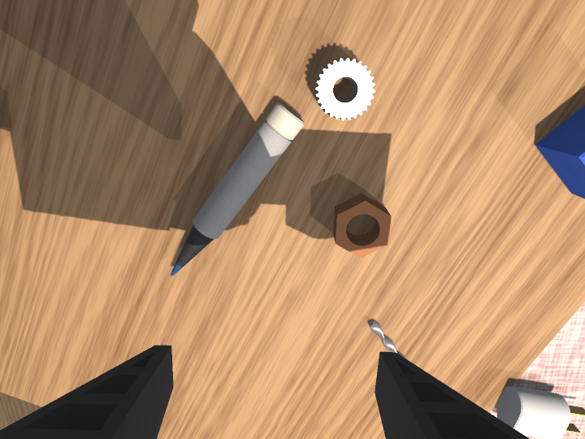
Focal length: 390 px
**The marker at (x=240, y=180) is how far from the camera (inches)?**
It's about 7 inches away.

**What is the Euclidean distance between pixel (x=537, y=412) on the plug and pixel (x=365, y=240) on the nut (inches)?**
It comes to 5.5 inches.

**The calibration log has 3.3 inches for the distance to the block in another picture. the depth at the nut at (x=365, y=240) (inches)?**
7.7 inches, roughly.

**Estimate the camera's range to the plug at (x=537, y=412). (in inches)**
About 8.5 inches from the camera.

